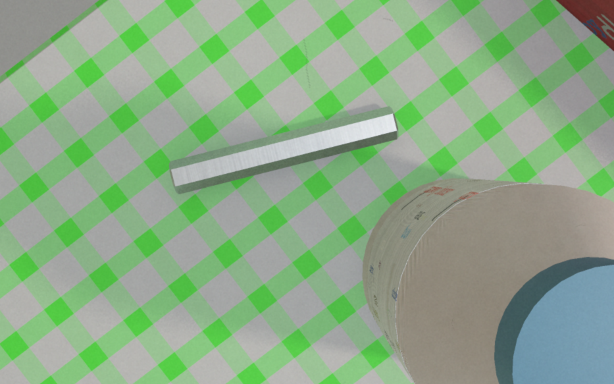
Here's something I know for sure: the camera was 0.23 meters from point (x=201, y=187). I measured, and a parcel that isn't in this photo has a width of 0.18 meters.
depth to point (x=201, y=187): 0.23 meters
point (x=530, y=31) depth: 0.235 meters
